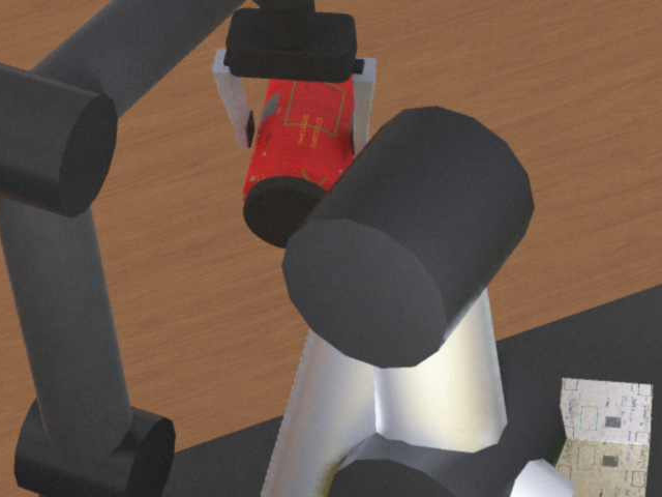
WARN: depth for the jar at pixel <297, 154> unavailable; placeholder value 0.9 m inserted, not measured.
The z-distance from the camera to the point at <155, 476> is 2.5 m.
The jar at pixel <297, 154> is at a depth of 2.7 m.
